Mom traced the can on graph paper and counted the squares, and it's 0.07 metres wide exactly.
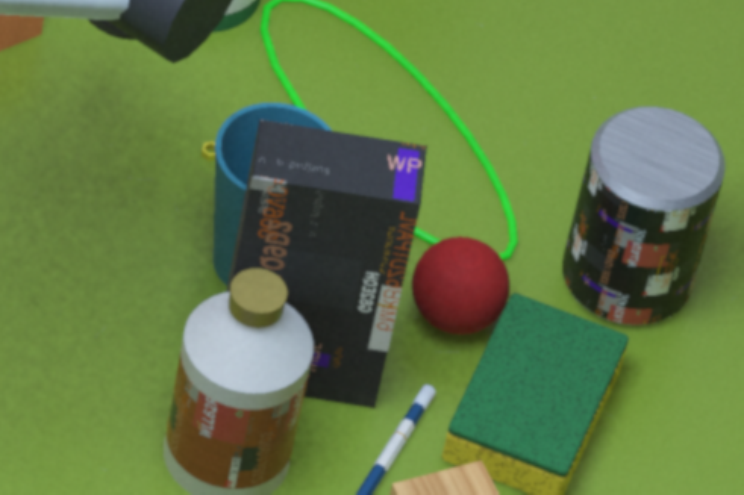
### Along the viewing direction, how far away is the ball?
3.43 metres

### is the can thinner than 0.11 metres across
yes

